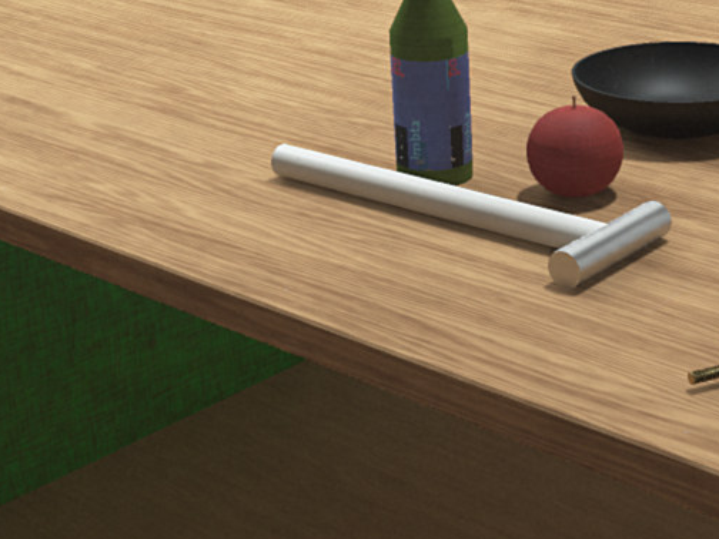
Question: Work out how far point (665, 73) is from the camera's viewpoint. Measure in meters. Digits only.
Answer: 1.489

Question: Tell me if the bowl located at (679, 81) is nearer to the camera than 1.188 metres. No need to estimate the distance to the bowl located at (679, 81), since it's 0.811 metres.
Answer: Yes

